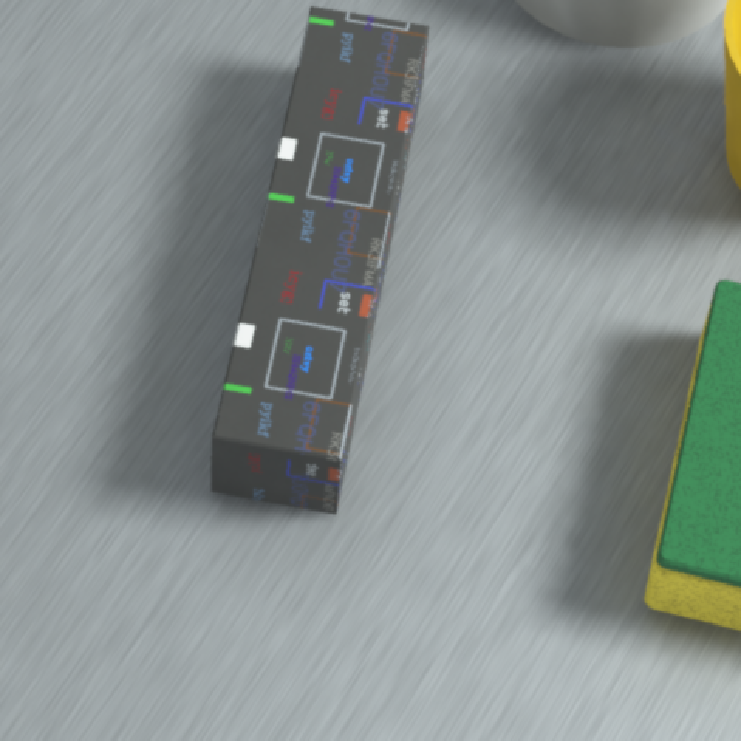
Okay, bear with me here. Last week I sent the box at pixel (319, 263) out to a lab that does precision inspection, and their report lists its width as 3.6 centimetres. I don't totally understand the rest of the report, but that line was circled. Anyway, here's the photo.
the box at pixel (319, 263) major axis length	14.6 centimetres
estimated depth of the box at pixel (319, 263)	81.2 centimetres
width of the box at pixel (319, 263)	3.6 centimetres
